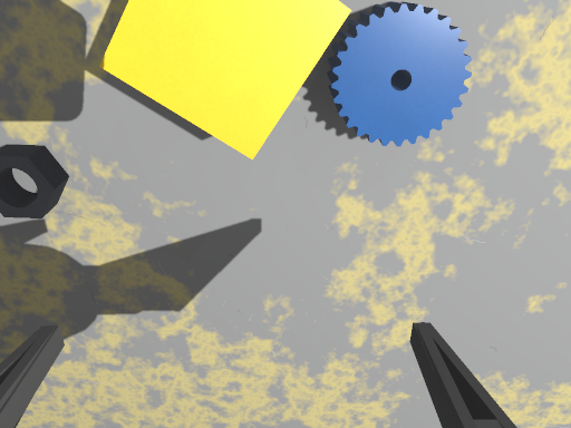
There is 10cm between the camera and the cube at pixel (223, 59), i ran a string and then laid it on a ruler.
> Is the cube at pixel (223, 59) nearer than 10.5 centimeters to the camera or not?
yes
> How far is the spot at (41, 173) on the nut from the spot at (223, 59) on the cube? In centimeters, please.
8.1 centimeters
